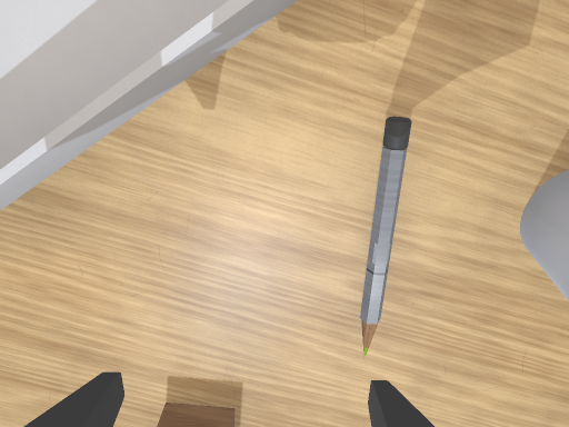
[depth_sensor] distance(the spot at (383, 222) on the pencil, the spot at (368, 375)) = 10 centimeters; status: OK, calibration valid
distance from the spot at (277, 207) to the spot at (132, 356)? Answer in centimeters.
12.3 centimeters
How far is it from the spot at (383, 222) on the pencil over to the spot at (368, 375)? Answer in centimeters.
10 centimeters
